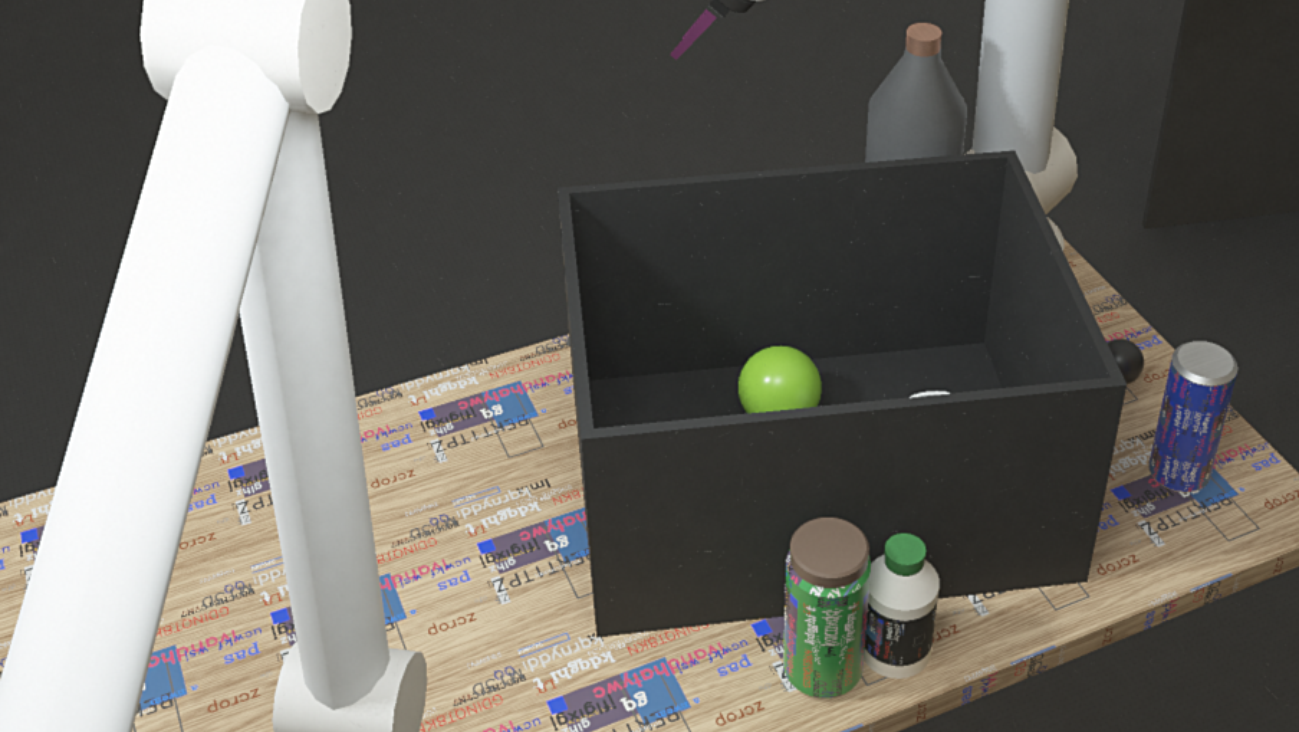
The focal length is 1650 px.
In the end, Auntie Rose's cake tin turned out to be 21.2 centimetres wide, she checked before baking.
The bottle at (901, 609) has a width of 5 centimetres.
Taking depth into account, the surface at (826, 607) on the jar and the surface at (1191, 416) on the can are 37.8 centimetres apart.
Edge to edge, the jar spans 5.9 centimetres.
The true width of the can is 5.1 centimetres.
